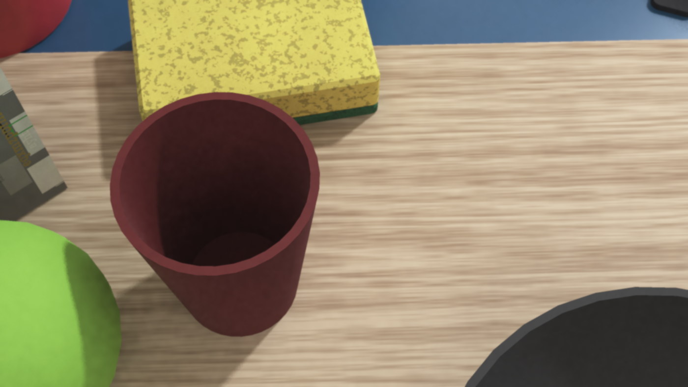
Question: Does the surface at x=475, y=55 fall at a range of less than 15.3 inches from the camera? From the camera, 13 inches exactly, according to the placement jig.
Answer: yes

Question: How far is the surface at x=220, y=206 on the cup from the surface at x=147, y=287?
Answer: 1.5 inches

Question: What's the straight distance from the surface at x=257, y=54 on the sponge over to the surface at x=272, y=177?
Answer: 2.4 inches

